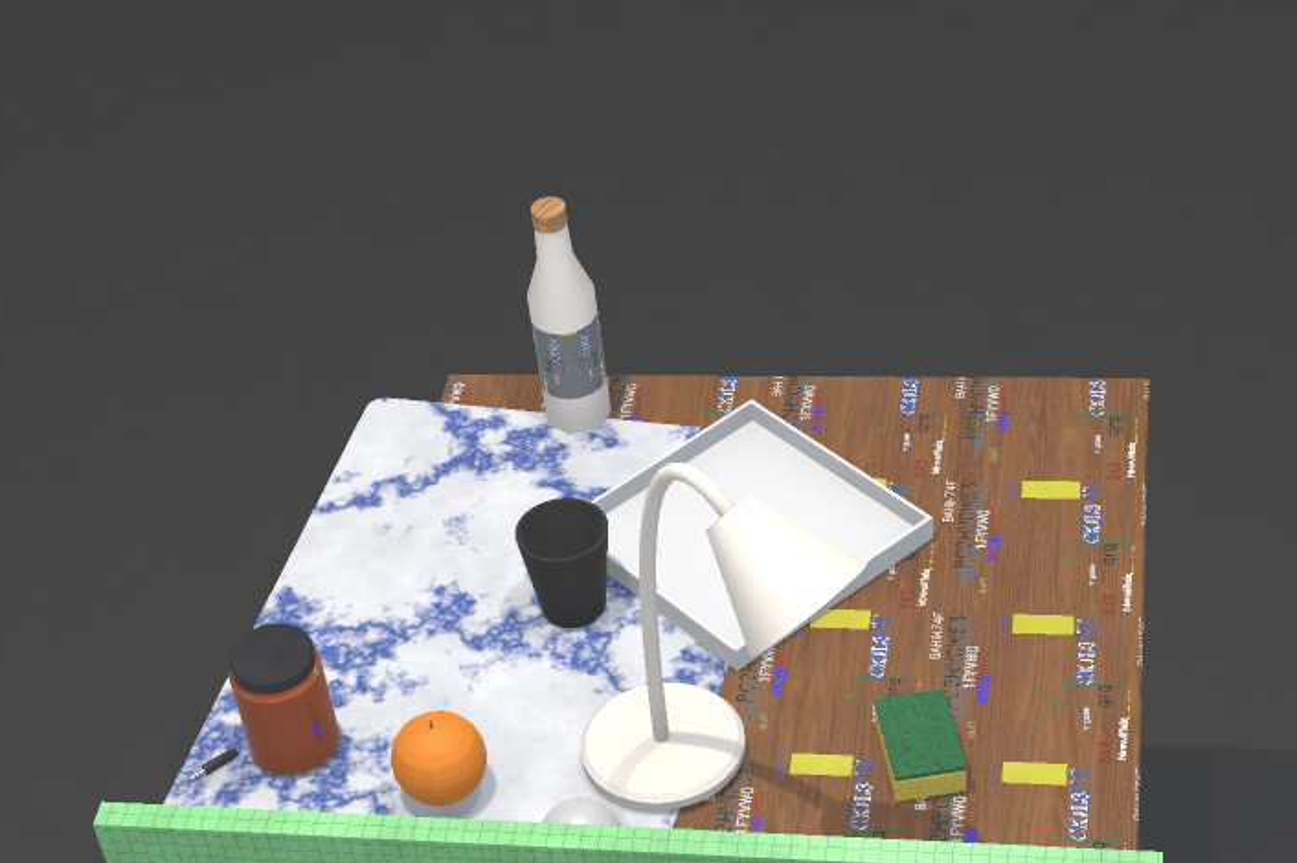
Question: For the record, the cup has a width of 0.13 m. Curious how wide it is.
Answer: 0.13 m

